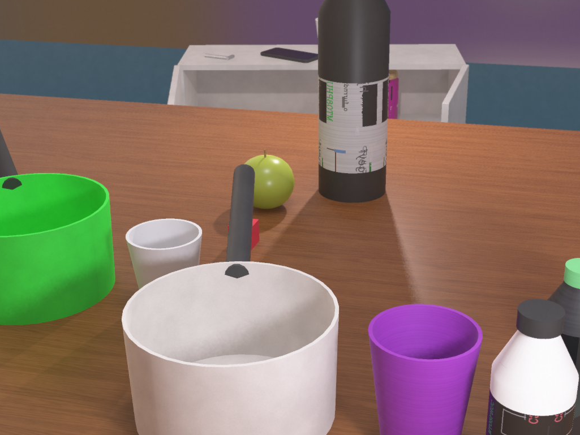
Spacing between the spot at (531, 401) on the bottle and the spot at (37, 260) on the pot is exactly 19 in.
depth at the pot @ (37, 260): 33.8 in
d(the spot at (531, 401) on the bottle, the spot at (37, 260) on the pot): 19 in
